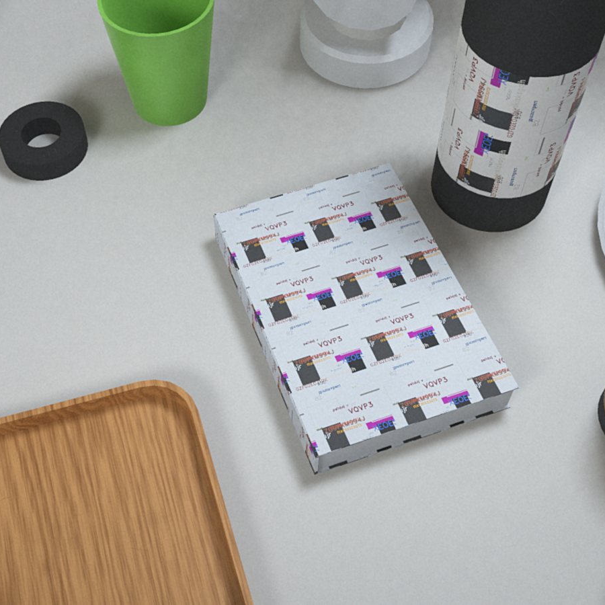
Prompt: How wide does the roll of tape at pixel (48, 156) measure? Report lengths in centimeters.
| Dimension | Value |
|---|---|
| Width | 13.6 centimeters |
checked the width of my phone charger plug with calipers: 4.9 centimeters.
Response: 13.6 centimeters

